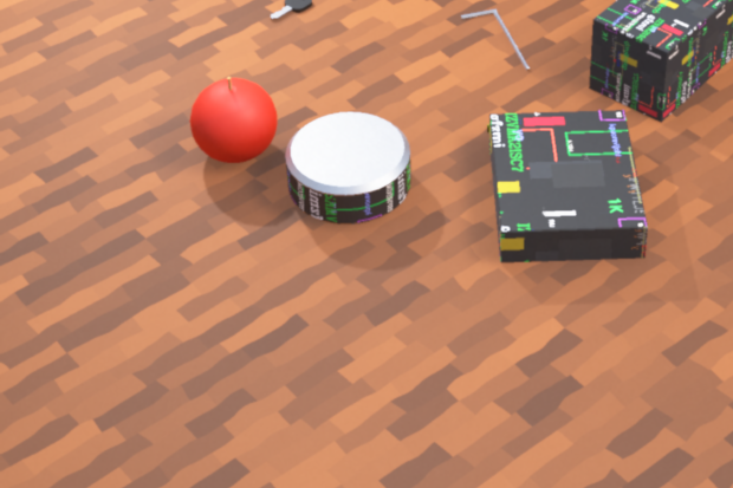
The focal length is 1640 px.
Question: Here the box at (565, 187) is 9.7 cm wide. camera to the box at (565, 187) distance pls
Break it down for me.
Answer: Real size ≈ 9.7 cm (as stated)
Edges: (493, 188), (639, 183)
Size in the image = √((639 - 493)² + (188 - 183)²) = 146 px
Distance = focal length · real size / size in the image = 1640 · 9.7 / 146 = 109.0 cm
